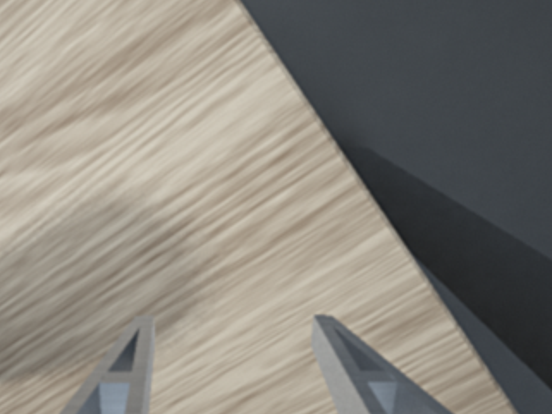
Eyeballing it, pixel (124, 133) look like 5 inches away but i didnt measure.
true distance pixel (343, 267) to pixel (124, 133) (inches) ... 4
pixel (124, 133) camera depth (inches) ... 7
